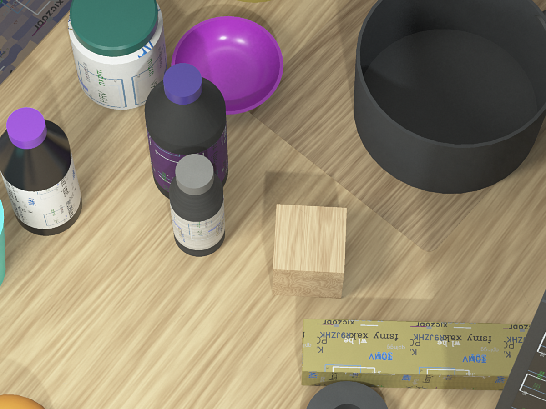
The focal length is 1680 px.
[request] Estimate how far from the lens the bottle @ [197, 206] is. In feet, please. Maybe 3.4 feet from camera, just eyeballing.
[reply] 4.4
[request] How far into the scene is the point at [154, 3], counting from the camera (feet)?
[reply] 4.6
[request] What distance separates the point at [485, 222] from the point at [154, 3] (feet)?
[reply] 1.1
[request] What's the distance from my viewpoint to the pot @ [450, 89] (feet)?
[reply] 4.9
